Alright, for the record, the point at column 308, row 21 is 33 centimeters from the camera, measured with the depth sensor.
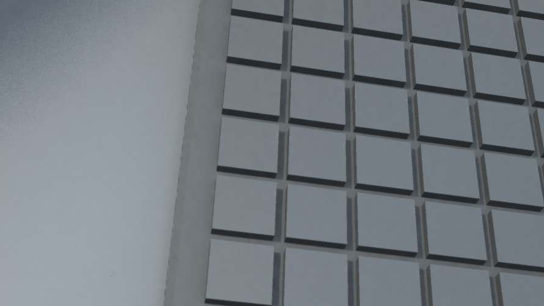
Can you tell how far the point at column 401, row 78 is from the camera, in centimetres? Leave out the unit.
32.1
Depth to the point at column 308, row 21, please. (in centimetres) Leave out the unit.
33
